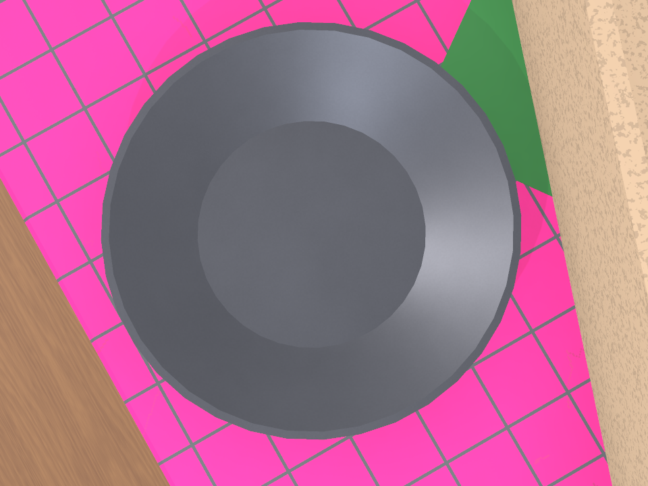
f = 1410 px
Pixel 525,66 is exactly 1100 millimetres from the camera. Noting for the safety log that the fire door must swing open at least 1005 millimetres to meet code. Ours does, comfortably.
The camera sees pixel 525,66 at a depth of 1100 millimetres.
